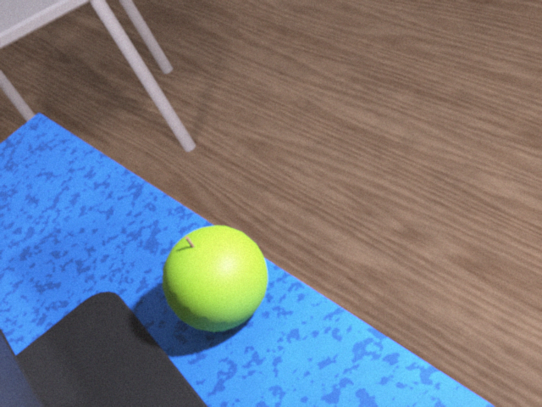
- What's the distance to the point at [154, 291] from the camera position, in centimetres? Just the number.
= 72.7
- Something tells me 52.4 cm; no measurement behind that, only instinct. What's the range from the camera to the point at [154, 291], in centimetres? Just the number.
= 72.7
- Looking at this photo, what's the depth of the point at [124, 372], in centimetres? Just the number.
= 66.2
